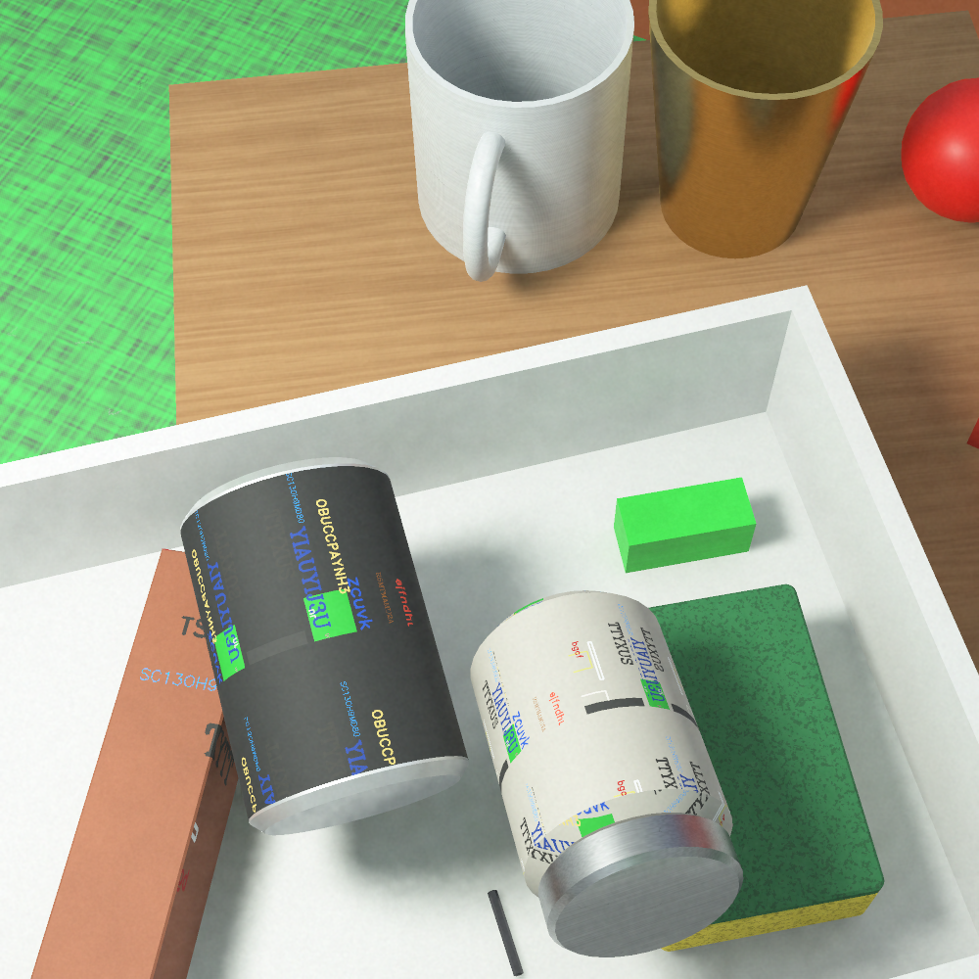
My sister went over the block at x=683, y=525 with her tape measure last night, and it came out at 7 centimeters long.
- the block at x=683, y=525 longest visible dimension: 7 centimeters
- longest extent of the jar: 15 centimeters
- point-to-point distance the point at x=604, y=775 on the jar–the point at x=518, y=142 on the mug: 36 centimeters
